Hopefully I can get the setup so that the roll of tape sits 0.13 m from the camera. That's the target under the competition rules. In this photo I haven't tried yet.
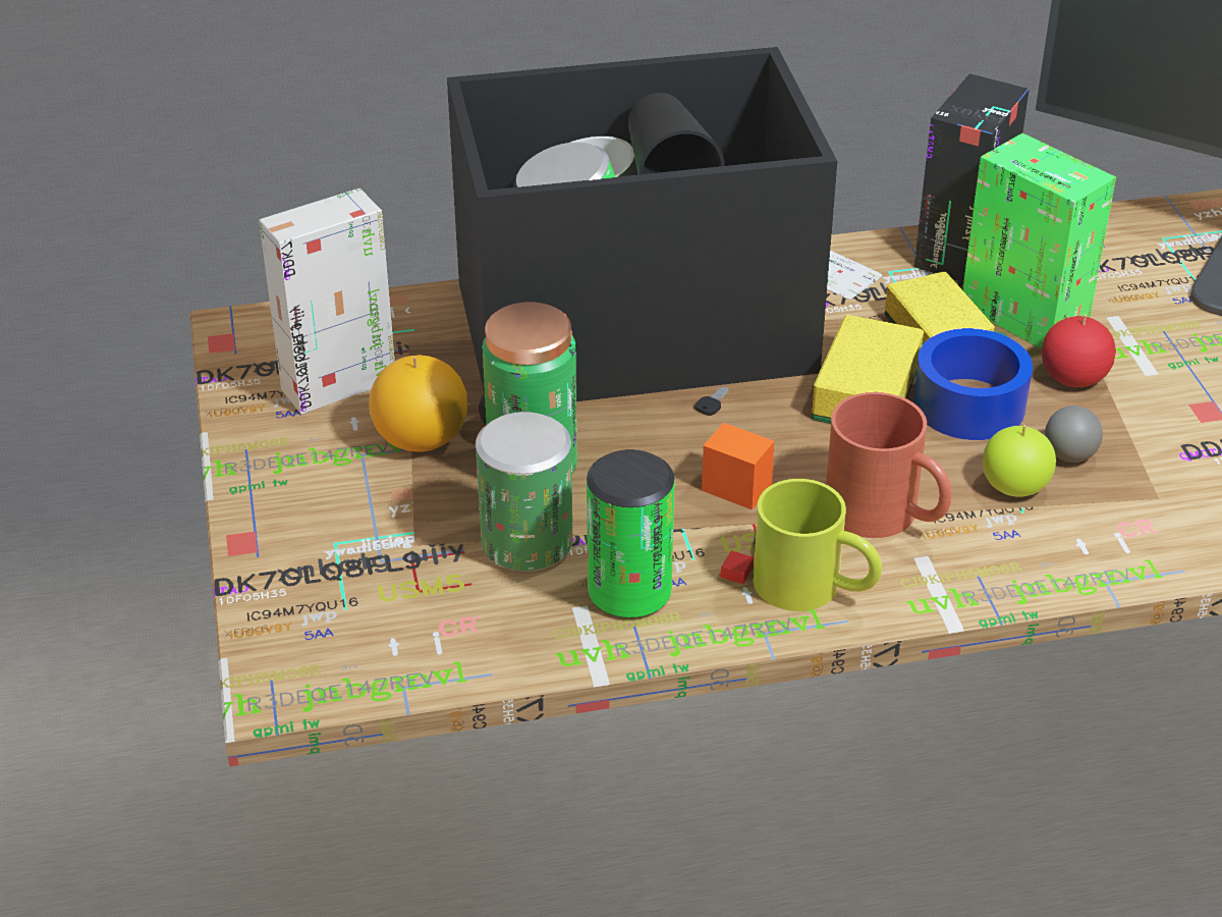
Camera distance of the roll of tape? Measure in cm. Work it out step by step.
Actual span ≈ 9.4 cm
Edges: (916, 376), (1027, 392)
Span in pixels = √((1027 − 916)² + (392 − 376)²) = 112 px
Focal length ≈ 2030 px
Depth = focal length × actual span ÷ span in pixels = 2030 × 9.4 ÷ 112 = 170.4 cm
